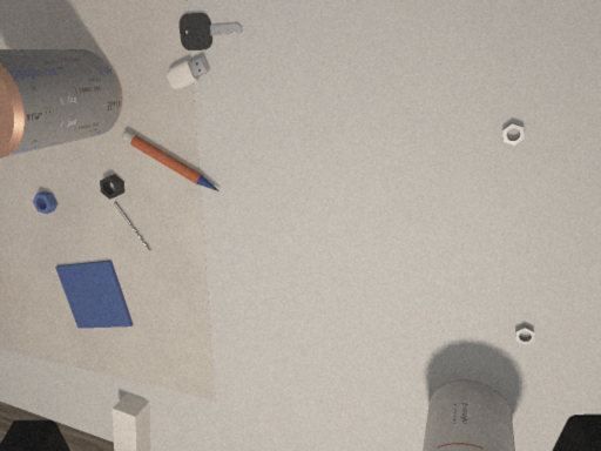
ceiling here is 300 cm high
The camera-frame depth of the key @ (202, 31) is 38.2 cm.
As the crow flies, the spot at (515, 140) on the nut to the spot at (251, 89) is 19.8 cm.
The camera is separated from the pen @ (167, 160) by 42.2 cm.
